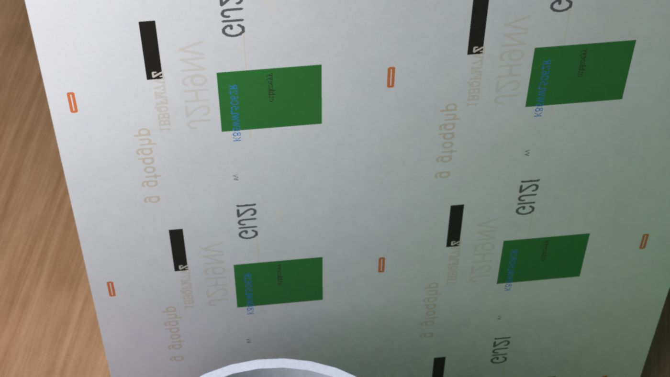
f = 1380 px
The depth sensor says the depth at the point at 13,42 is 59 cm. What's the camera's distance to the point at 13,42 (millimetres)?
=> 590 millimeters
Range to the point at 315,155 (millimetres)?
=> 359 millimeters
